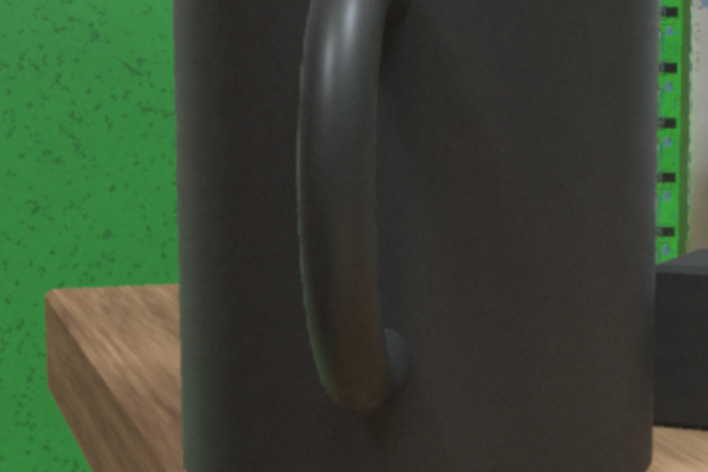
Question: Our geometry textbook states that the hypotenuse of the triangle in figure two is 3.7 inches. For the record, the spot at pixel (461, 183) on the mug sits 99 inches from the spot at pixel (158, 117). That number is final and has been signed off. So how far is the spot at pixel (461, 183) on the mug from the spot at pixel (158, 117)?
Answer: 99 inches

